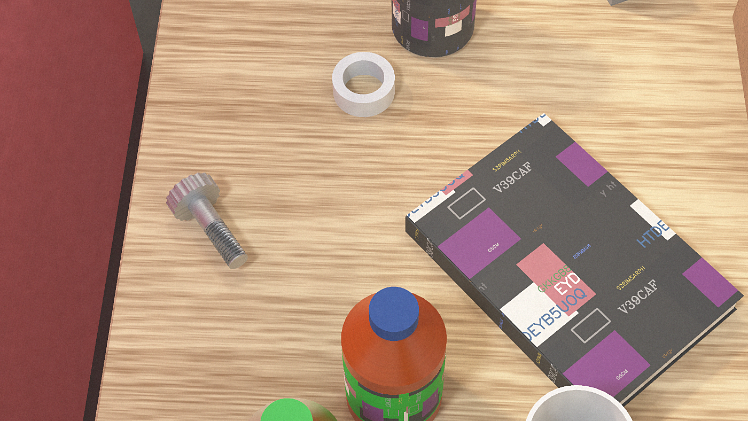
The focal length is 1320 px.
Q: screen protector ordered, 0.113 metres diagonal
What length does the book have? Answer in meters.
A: 0.201 metres
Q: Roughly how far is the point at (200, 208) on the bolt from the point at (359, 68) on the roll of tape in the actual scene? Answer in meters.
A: 0.177 metres
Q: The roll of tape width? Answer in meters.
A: 0.047 metres
